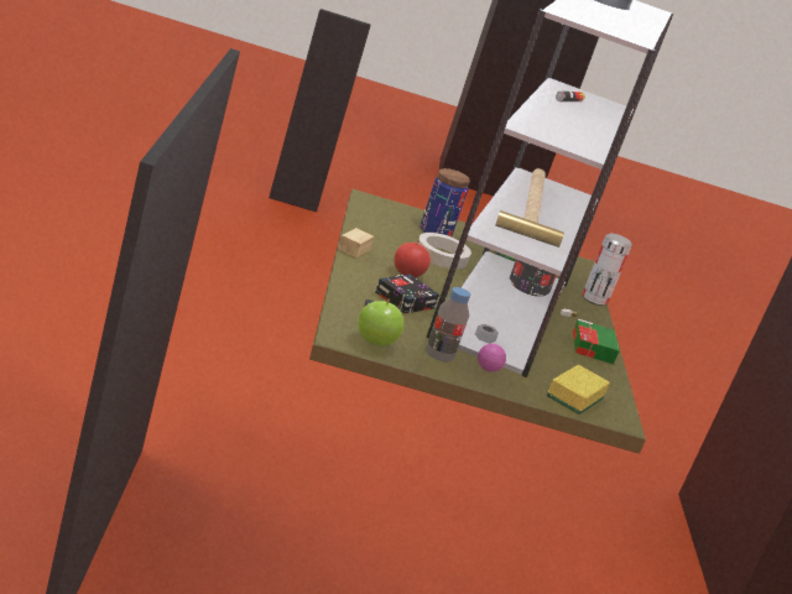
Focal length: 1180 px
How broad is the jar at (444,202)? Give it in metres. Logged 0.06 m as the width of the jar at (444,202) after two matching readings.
0.06
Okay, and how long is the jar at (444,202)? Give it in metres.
0.12
